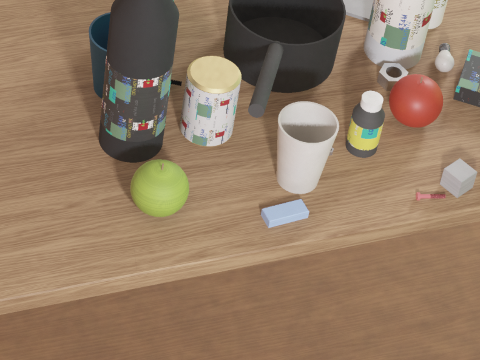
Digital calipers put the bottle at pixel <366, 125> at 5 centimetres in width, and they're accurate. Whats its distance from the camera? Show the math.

True size: about 5.0 cm (given)
Edge pixels: (351, 120), (381, 128)
Size in pixels = sqrt((381 - 351)^2 + (128 - 120)^2) = 31 px
Focal length: about 1780 px
Depth = focal length * true size / size in pixels = 1780 * 5.0 / 31 = 287.1 cm
